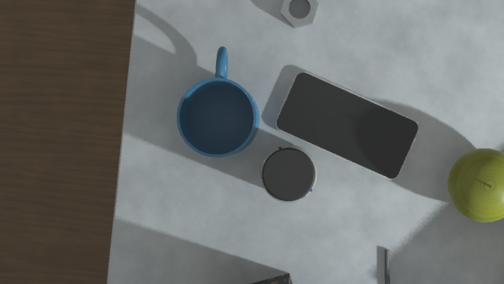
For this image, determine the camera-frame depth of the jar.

109.9 cm.

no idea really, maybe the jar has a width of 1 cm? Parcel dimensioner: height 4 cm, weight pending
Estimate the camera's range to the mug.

122.5 cm.

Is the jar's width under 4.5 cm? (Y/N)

N.

